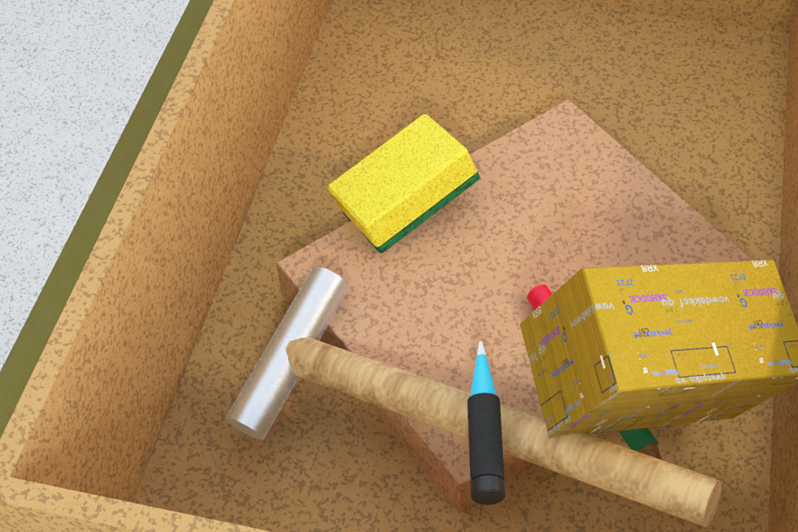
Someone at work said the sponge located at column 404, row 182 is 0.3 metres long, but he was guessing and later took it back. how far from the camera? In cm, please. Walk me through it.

Actual size ≈ 8.7 cm
Opposite edges: (352, 221), (458, 142)
Size in pixels = √((458 - 352)² + (221 - 142)²) = 132 px
Focal length ≈ 1190 px
Distance = focal length · actual size / size in pixels = 1190 · 8.7 / 132 = 78.4 cm
